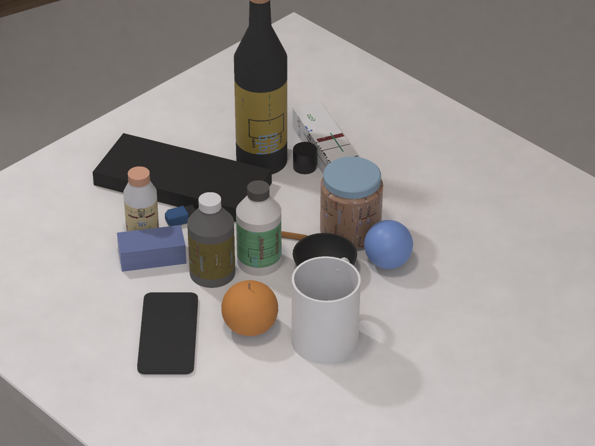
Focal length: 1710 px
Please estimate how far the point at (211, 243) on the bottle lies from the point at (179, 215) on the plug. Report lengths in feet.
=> 0.5
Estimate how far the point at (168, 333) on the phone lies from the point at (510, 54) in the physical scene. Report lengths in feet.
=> 6.4
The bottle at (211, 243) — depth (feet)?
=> 7.5
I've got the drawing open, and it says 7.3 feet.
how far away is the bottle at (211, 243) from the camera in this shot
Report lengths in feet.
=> 7.3
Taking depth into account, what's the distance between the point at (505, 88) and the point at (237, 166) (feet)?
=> 4.8
